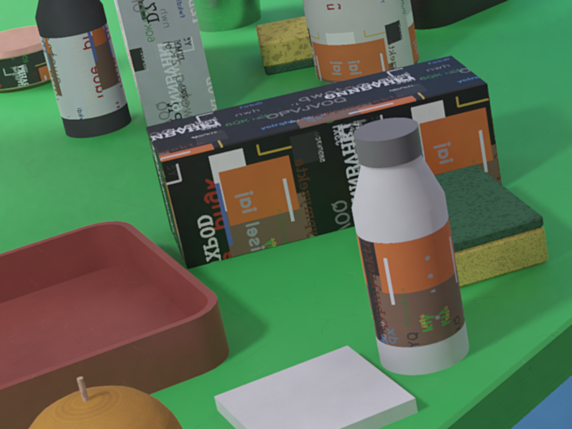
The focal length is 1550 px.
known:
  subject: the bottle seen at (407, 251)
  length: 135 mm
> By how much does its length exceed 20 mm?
115 mm
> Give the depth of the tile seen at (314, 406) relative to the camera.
785 mm
